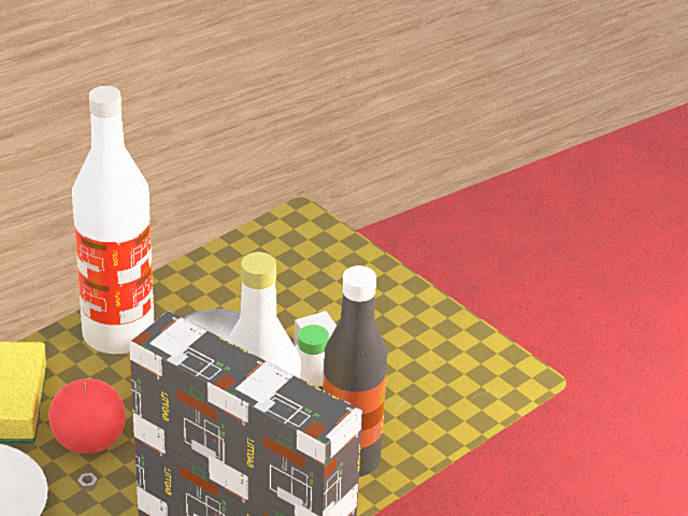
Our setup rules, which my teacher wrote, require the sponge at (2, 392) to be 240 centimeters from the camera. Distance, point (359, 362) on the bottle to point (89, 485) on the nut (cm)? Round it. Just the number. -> 29
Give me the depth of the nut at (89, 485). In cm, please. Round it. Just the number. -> 179
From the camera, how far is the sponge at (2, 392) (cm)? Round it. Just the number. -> 184
